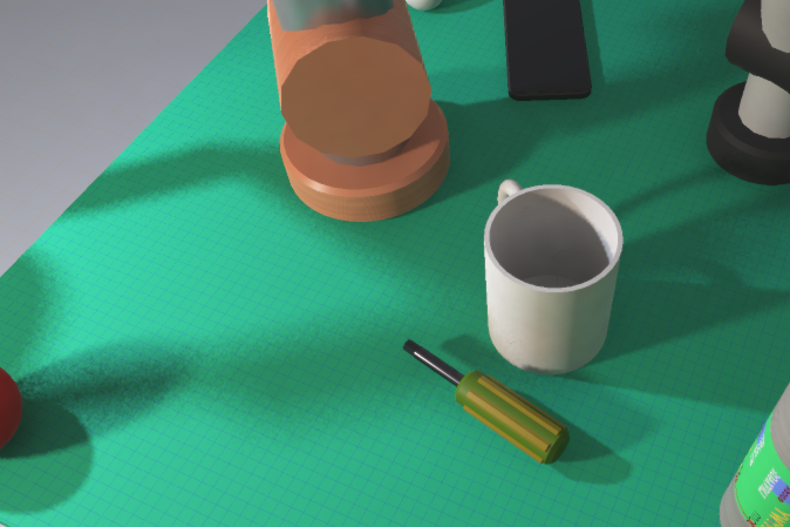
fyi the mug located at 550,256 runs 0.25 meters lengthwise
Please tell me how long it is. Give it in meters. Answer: 0.25 meters.
